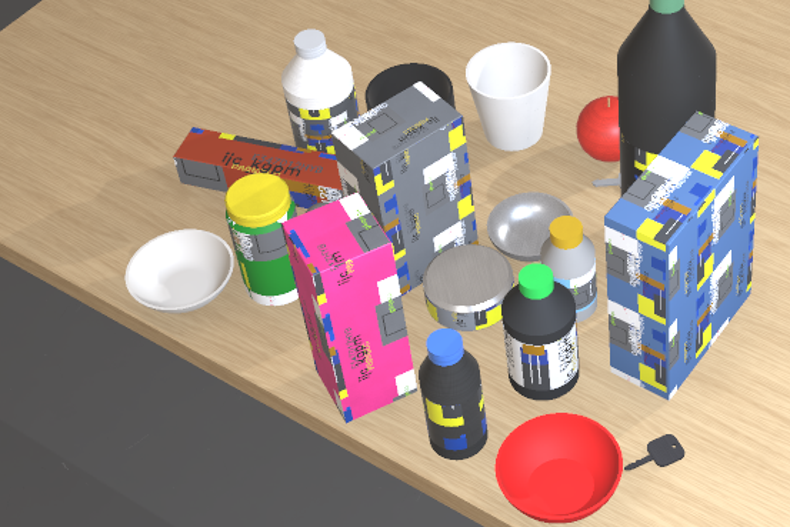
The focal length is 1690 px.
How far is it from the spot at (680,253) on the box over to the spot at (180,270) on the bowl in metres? My estimate is 0.53 metres.
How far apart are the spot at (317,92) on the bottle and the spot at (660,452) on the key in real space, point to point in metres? roughly 0.5 metres
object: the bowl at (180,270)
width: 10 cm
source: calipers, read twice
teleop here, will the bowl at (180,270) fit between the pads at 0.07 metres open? No
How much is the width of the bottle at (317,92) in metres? 0.07 metres
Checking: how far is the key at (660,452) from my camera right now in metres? That's 1.49 metres.
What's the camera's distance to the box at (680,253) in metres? That's 1.41 metres.
